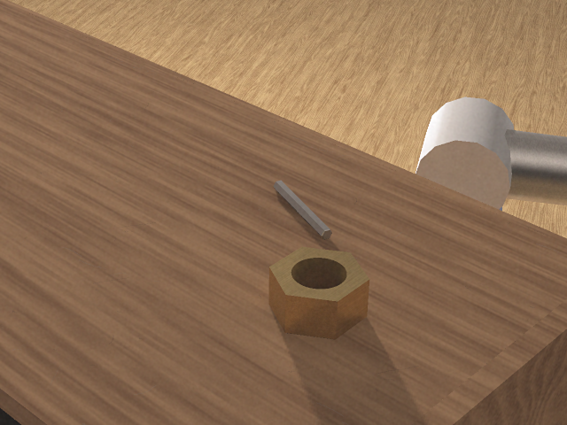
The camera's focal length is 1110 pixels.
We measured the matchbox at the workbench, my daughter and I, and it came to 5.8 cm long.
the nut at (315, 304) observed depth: 39.1 cm
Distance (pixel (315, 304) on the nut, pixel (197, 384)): 5.1 cm
